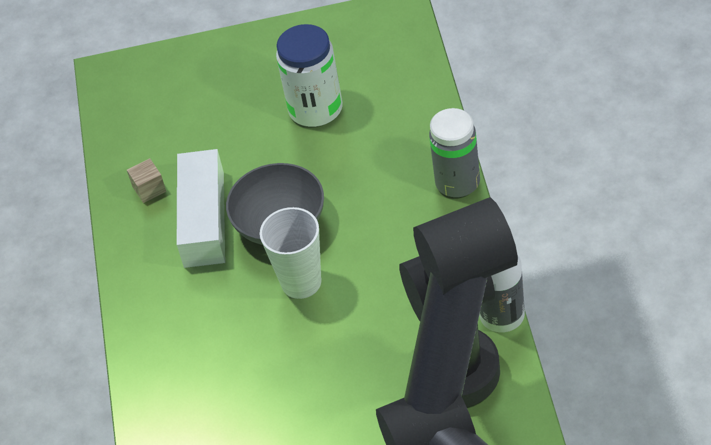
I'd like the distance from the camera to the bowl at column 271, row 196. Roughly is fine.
Roughly 2.4 meters.
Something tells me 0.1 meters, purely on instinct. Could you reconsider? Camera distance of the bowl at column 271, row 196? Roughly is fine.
Roughly 2.4 meters.
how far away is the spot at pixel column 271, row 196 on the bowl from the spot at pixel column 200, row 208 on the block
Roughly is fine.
Roughly 0.1 meters.
